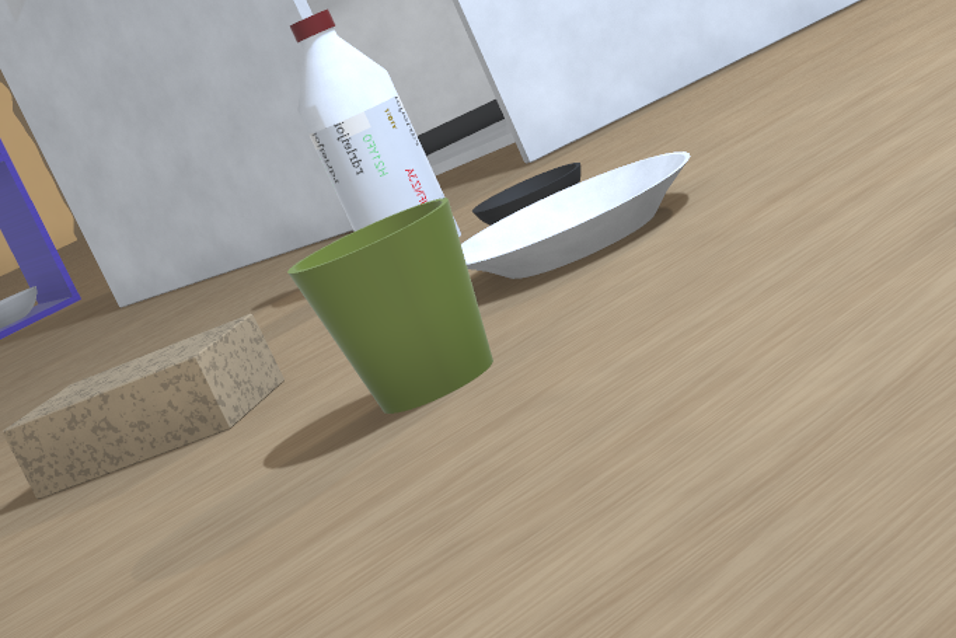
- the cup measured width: 65 mm.
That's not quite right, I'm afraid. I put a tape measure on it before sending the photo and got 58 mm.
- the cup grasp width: 58 mm.
